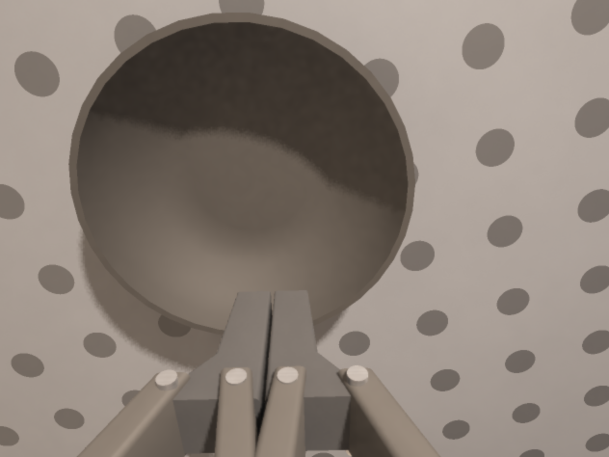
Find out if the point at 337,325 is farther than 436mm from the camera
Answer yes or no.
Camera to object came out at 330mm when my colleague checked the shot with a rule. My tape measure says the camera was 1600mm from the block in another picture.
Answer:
no
